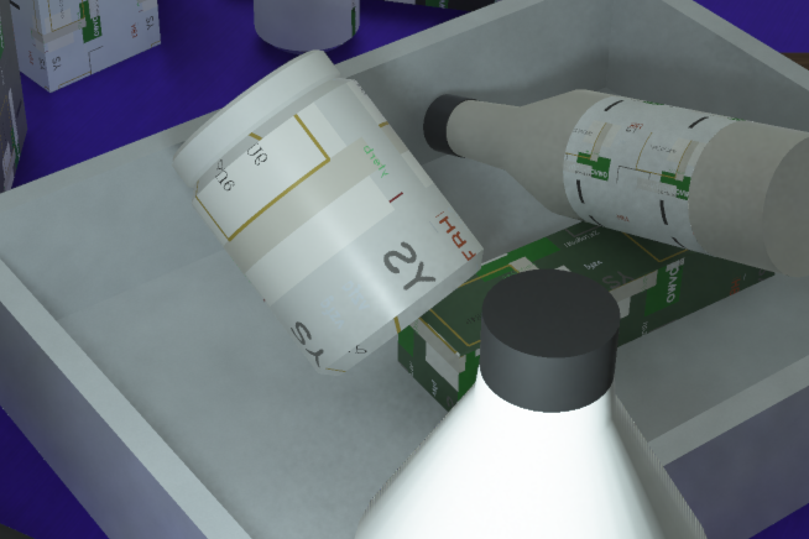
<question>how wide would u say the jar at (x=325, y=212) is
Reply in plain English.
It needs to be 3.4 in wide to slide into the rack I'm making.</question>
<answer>The true width of the jar at (x=325, y=212) is 4.4 in.</answer>
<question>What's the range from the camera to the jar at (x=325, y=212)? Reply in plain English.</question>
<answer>Measured from the camera, the jar at (x=325, y=212) is 29.3 in away.</answer>
